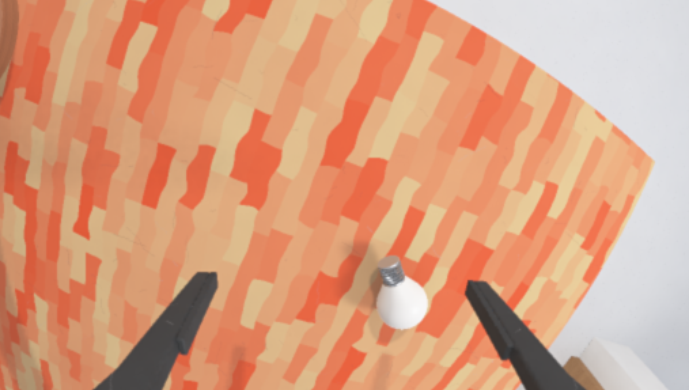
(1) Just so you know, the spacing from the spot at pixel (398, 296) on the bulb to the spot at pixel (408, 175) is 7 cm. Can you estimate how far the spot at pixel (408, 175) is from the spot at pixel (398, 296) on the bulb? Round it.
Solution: 7 cm.
